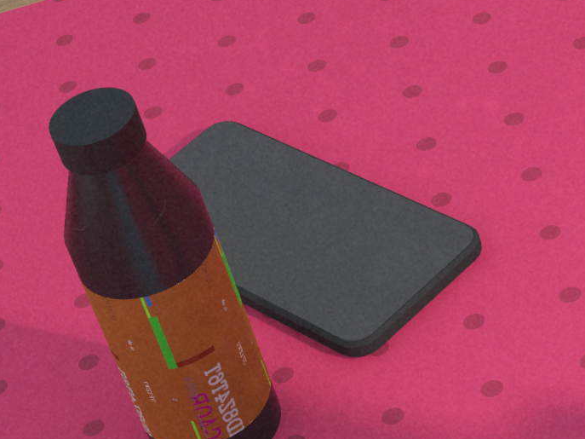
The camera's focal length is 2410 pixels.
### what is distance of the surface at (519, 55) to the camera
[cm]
101.4 centimeters

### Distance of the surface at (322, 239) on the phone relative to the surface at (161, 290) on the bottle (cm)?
14 centimeters

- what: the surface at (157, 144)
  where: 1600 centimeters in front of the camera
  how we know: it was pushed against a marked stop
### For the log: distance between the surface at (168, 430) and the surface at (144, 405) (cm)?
1.3 centimeters

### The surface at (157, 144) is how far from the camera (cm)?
That 1600 centimeters doesn't fit this picture. I'd estimate 103.3 centimeters.

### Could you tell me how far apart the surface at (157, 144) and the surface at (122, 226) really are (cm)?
23.1 centimeters

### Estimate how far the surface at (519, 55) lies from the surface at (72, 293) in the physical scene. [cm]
21.3 centimeters

